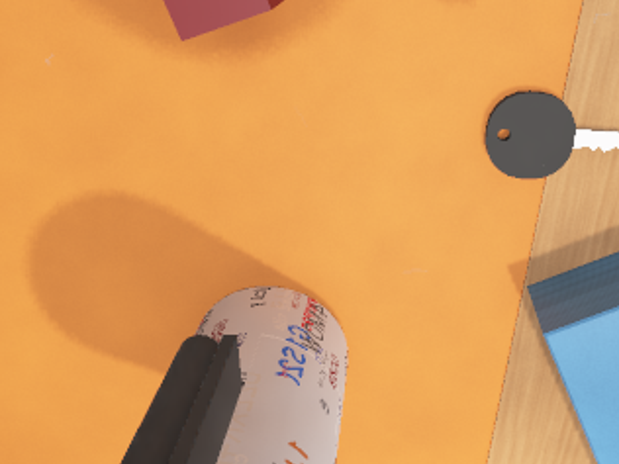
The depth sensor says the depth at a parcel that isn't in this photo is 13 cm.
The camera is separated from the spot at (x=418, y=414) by 27.2 cm.
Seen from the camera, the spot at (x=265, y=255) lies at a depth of 25.2 cm.
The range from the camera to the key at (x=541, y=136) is 22 cm.
